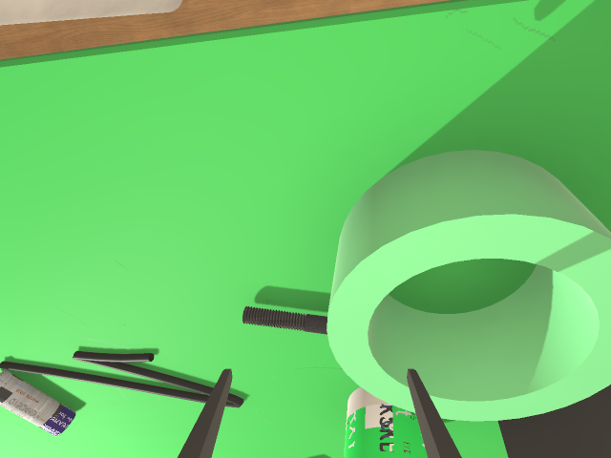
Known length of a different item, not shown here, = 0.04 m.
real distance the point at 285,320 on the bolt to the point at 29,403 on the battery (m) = 0.262
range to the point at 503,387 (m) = 0.14
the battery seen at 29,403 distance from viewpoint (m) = 0.296
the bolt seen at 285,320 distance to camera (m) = 0.189
